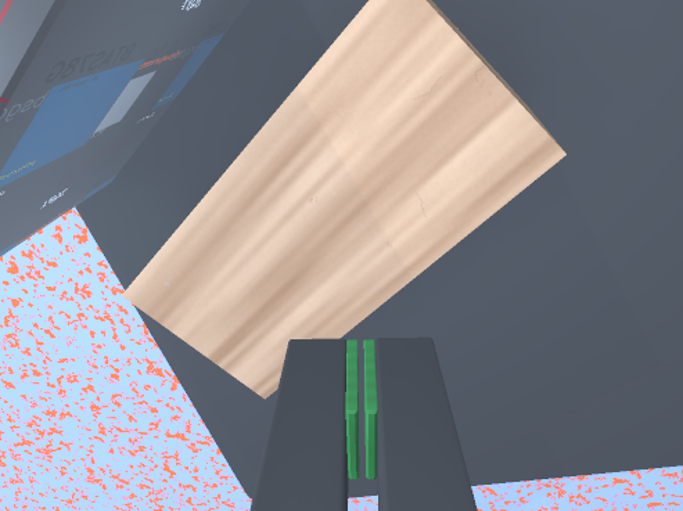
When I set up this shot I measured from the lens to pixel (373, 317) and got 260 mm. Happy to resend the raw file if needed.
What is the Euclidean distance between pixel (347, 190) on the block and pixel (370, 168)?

10 mm

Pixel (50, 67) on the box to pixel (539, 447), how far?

293 mm

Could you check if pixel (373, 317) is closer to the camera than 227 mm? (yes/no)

no

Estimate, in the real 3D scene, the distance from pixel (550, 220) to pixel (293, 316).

122 mm

